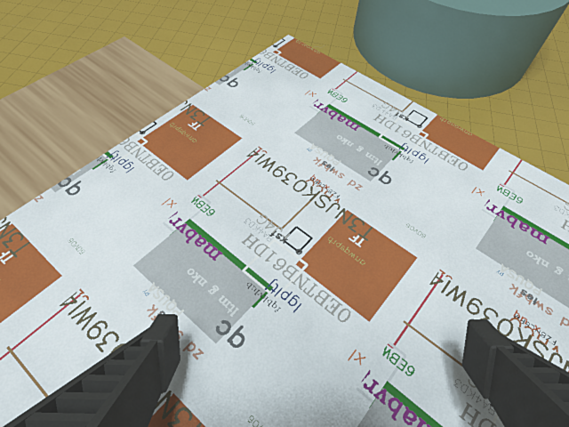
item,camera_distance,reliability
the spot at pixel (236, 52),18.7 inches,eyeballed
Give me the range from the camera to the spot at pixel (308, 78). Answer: roughly 9 inches
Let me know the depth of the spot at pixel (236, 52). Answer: roughly 9.4 inches
